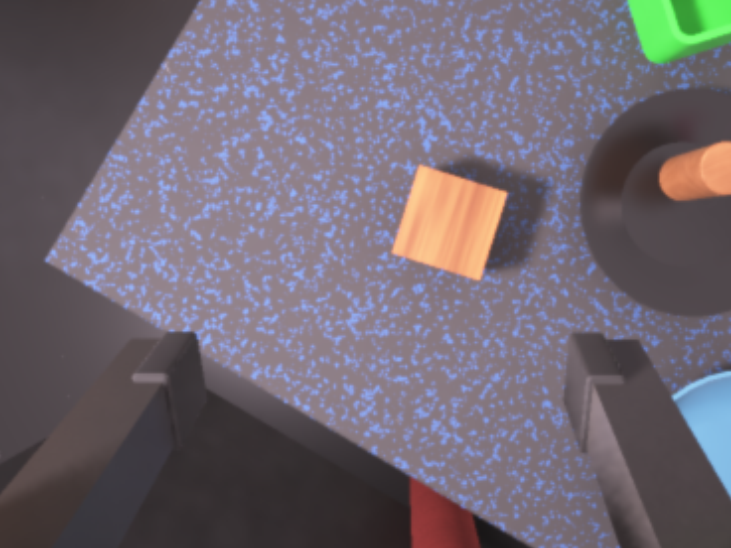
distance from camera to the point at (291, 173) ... 47 cm.
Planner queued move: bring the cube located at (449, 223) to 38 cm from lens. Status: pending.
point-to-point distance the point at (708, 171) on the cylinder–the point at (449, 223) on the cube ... 16 cm.
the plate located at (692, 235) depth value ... 45 cm.
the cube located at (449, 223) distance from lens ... 40 cm.
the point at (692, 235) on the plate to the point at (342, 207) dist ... 25 cm.
